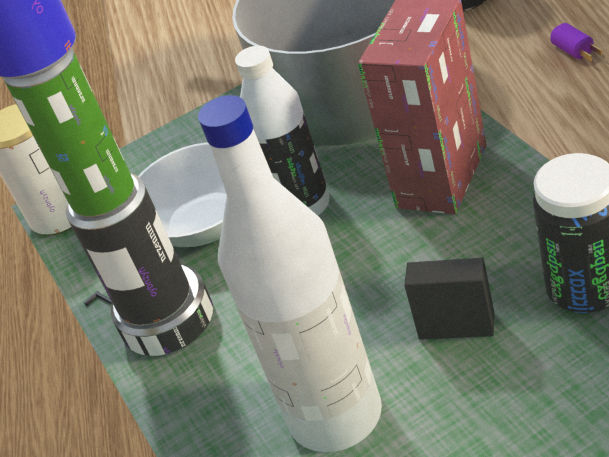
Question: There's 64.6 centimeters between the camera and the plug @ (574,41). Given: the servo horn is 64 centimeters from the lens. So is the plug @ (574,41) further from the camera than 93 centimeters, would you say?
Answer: Nope.

